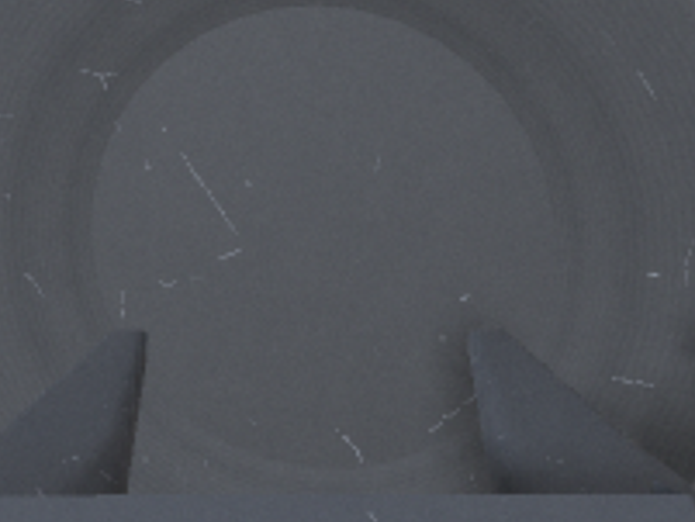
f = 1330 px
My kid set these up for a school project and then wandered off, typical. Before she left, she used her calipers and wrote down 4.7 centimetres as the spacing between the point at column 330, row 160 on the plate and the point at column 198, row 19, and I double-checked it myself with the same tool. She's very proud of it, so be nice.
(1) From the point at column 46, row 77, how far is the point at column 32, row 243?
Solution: 4.3 centimetres
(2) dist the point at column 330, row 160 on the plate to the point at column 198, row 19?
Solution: 4.7 centimetres
